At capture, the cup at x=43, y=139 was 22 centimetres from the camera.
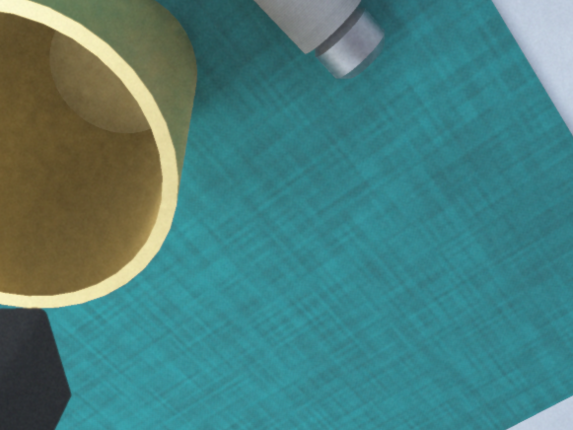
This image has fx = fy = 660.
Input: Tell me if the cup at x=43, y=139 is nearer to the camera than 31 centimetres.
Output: Yes
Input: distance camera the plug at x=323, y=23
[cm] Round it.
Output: 20
